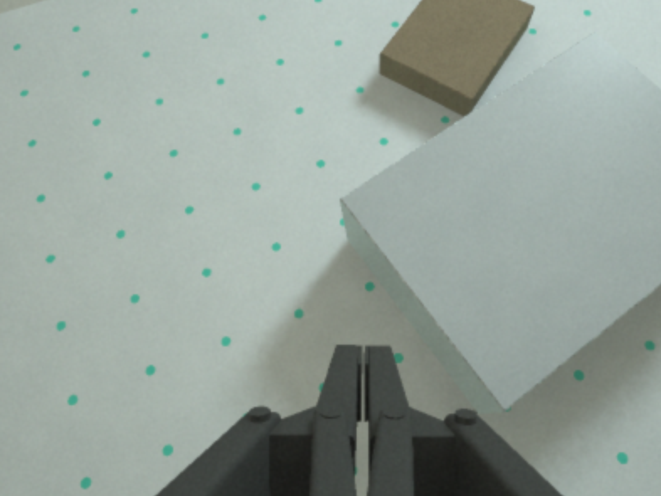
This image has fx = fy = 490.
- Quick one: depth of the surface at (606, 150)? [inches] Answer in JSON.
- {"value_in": 9.6}
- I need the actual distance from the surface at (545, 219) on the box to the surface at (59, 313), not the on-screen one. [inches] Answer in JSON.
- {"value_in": 11.3}
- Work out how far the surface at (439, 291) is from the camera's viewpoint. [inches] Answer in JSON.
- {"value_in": 9}
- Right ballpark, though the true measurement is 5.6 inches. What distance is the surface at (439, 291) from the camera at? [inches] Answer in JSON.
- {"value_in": 5.6}
